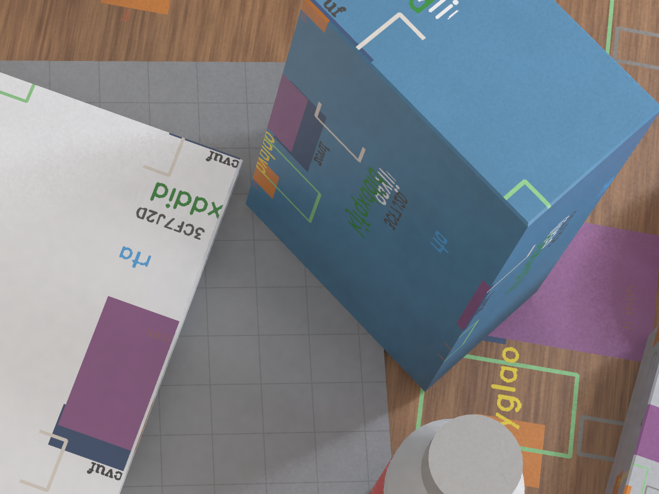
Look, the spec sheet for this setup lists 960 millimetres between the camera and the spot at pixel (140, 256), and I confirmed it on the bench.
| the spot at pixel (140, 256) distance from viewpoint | 960 millimetres |
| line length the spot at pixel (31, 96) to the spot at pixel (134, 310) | 109 millimetres |
